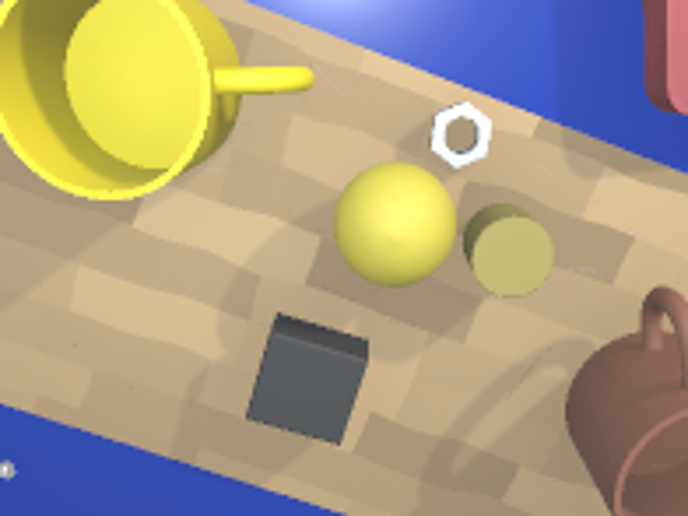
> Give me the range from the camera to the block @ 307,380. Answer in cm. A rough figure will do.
40 cm.
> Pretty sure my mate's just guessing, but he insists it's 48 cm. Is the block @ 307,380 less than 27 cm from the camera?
No.
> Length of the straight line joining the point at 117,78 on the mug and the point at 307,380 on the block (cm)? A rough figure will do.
17 cm.
